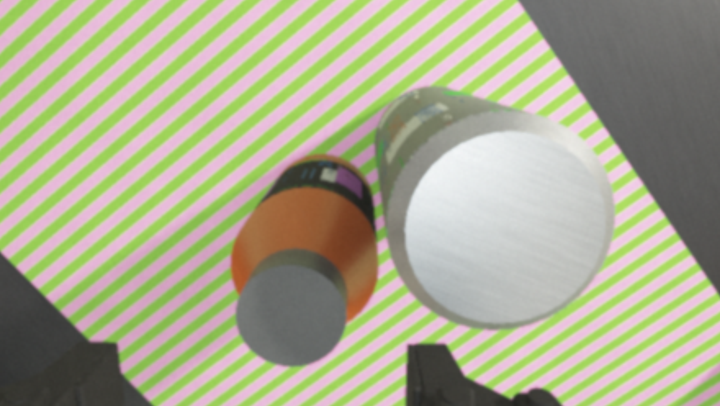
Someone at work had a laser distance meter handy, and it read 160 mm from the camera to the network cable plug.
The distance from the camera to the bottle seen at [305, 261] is 146 mm.
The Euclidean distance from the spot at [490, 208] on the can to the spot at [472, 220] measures 5 mm.
